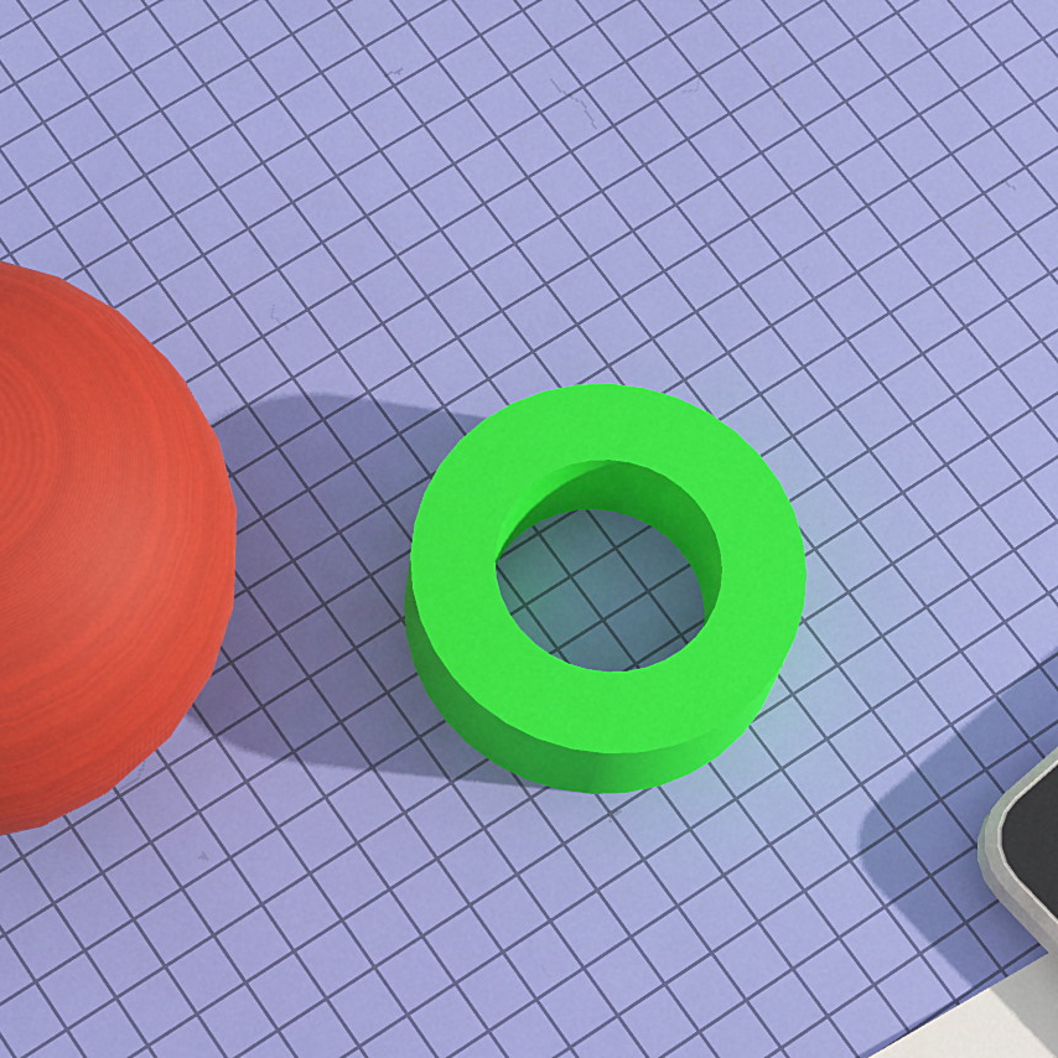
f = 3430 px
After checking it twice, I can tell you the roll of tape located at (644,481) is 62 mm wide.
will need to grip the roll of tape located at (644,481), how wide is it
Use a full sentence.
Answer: The roll of tape located at (644,481) has a width of 62 mm.
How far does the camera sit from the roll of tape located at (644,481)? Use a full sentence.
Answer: In camera coordinates, the roll of tape located at (644,481) has a depth of 552 mm.
